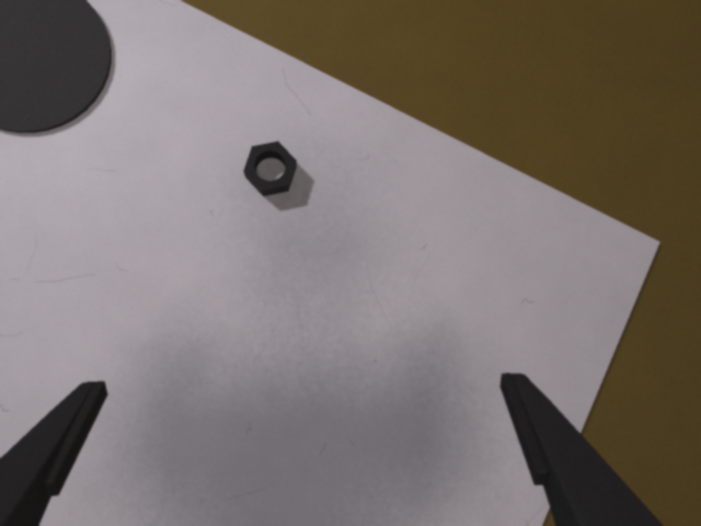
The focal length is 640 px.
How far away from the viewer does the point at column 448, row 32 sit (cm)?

38.5 cm.

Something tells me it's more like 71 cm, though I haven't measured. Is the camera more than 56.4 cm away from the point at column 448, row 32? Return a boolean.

False

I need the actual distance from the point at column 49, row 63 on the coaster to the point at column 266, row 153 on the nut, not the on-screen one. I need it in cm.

13.2 cm.

